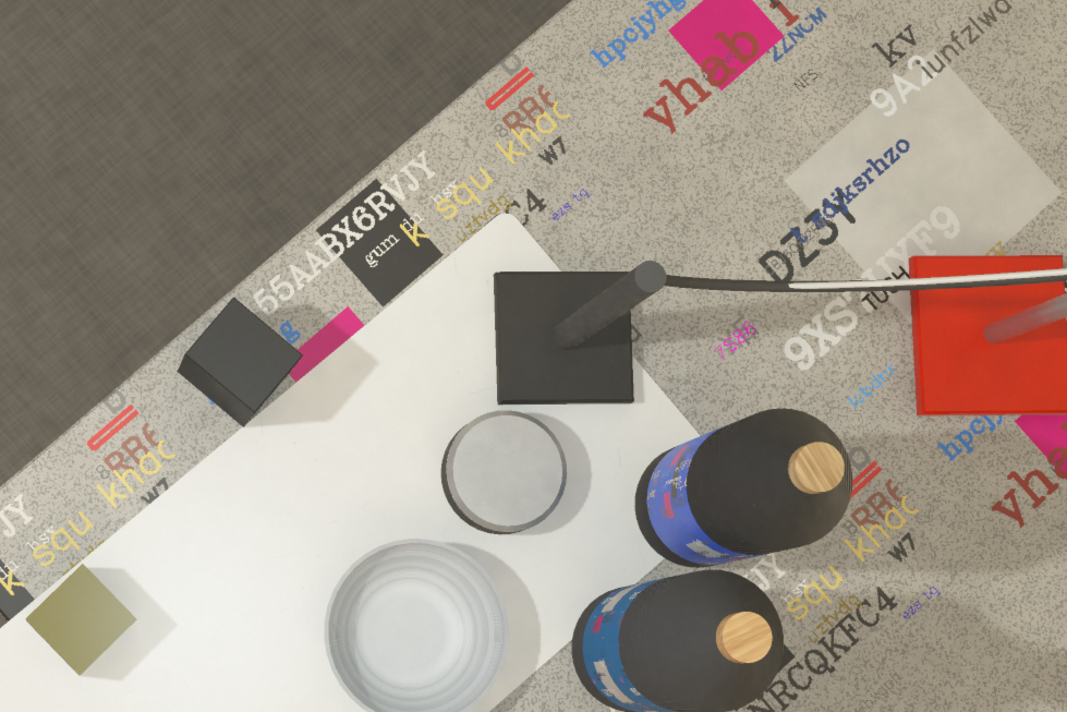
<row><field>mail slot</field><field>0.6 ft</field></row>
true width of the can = 0.3 ft
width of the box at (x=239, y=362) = 0.2 ft
